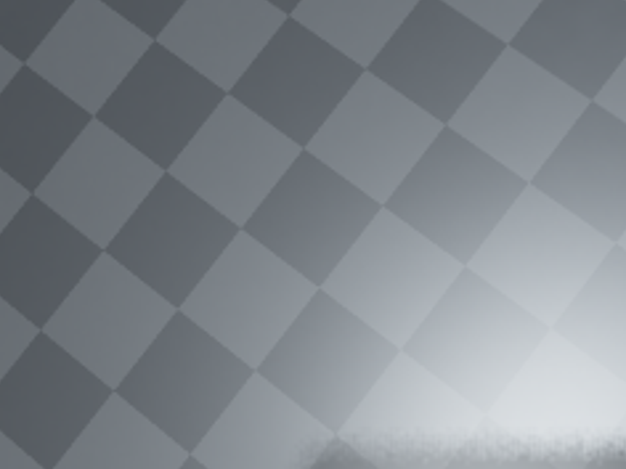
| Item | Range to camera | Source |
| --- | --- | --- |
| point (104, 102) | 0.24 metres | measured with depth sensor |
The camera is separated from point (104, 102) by 0.24 metres.
